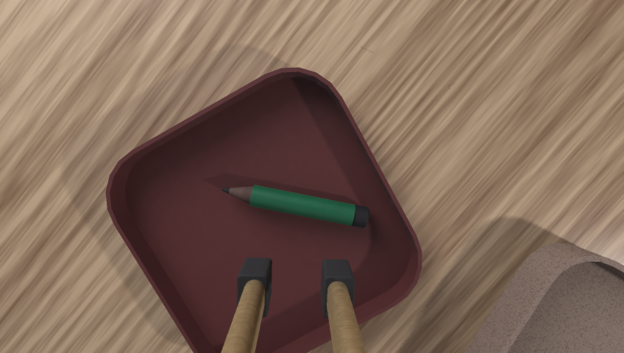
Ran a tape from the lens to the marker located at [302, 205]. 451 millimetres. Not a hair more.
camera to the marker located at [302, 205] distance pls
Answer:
451 millimetres
